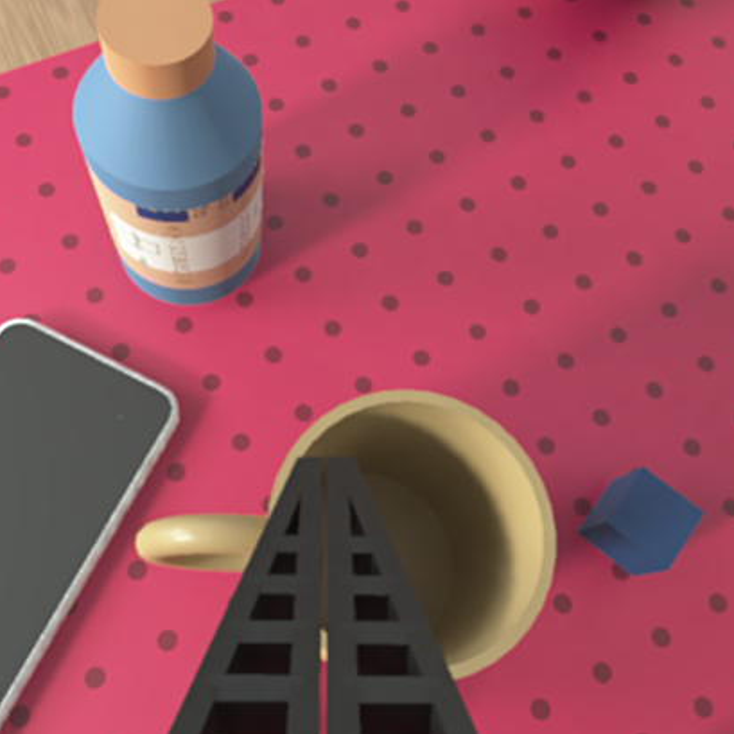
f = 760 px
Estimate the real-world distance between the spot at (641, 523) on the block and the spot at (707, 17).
Estimated: 261 millimeters.
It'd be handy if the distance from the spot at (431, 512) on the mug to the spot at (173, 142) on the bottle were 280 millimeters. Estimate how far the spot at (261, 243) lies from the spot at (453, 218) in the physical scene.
Just about 82 millimeters.
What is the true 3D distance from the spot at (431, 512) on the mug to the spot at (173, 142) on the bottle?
Close to 154 millimeters.
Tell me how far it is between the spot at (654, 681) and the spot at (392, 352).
Around 151 millimeters.
